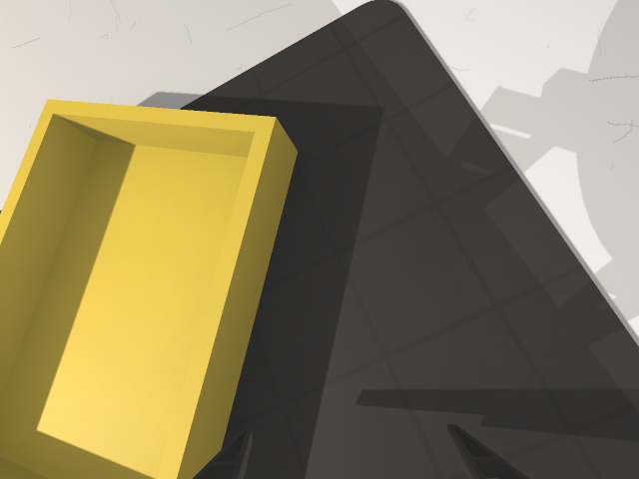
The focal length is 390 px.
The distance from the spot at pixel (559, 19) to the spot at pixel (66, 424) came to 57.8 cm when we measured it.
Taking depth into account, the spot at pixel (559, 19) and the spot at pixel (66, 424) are 57.8 cm apart.
